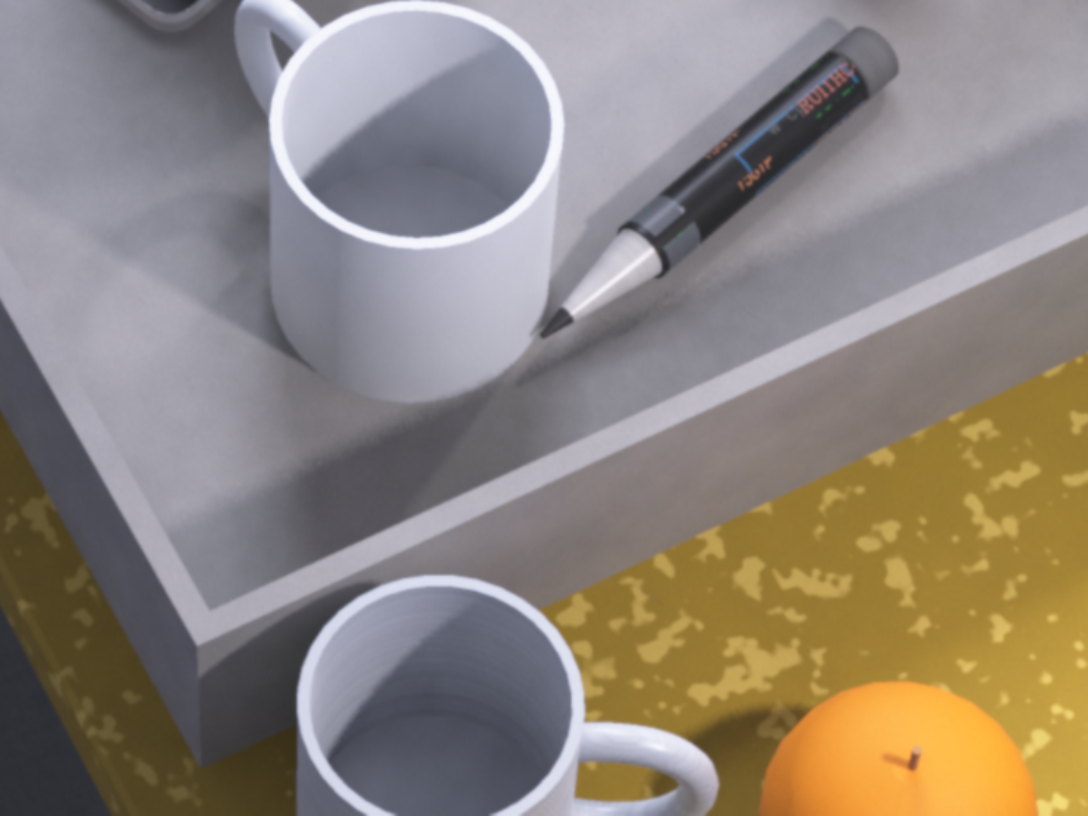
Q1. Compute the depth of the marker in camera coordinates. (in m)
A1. around 1.37 meters

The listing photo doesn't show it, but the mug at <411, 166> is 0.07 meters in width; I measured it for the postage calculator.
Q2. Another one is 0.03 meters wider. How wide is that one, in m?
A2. 0.1 meters

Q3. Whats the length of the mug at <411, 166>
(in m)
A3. around 0.1 meters

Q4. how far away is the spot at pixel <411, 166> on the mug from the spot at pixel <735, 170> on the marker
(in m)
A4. around 0.09 meters

